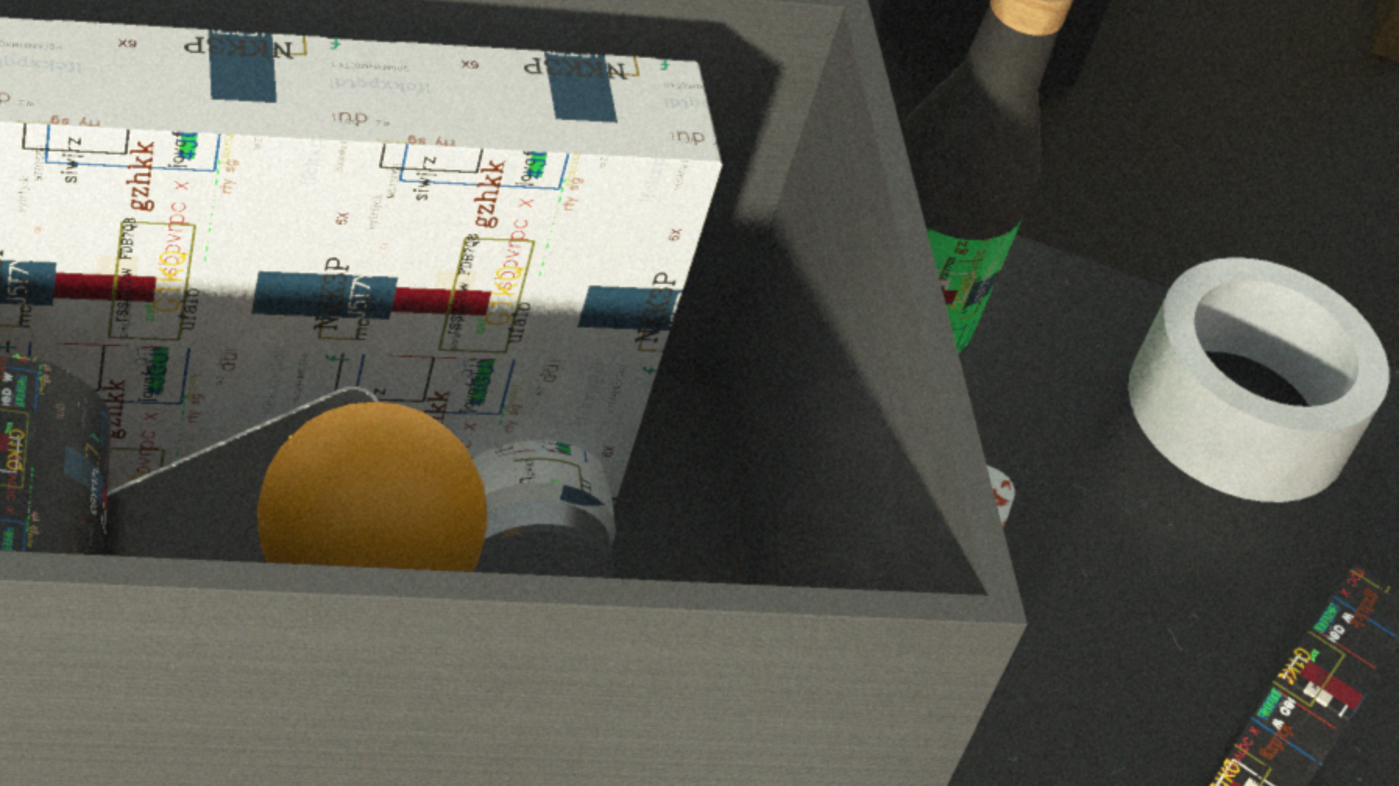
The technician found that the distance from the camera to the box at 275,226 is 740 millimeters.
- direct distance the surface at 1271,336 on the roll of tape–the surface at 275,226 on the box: 401 millimeters
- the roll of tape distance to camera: 974 millimeters
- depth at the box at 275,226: 740 millimeters
